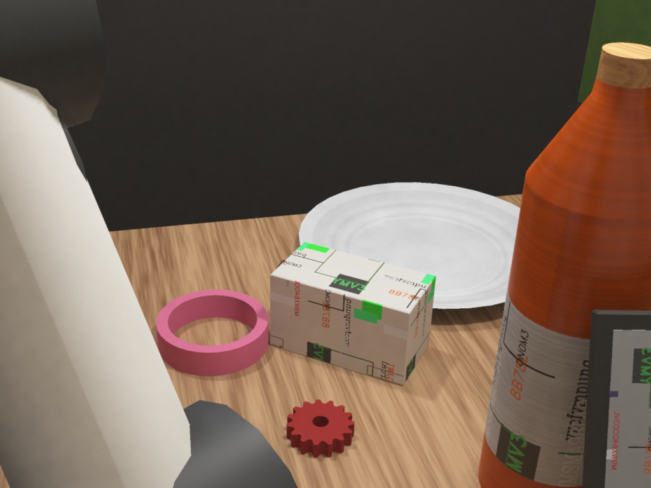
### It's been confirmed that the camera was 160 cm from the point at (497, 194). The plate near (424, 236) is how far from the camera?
106.7 cm

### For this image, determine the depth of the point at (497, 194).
160 cm

